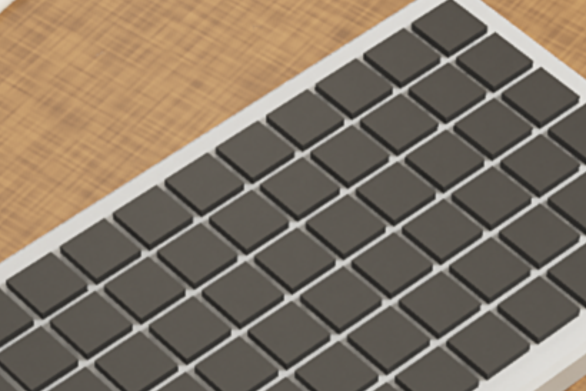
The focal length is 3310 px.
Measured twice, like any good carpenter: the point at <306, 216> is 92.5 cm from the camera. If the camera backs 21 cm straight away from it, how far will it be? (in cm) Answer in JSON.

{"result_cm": 113.5}

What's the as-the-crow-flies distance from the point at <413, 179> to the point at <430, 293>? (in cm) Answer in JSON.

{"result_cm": 4.3}

